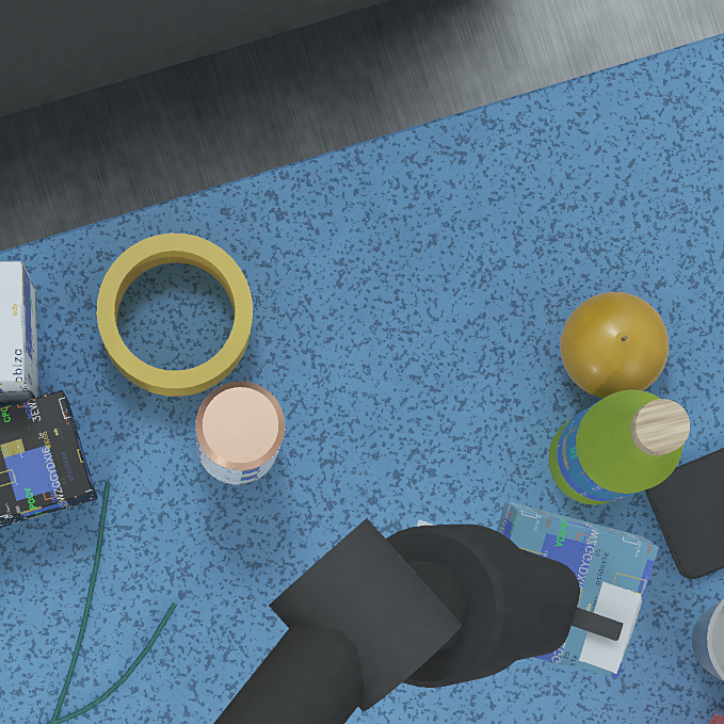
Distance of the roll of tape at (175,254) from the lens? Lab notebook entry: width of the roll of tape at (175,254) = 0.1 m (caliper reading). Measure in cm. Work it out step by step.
True size ~ 10.0 cm (given)
Endpoints: (97, 315), (252, 315)
Apparent size = 252 - 97 = 155 px
Focal length ~ 2380 px
Depth = focal length * true size / apparent size = 2380 * 10.0 / 155 = 153.5 cm
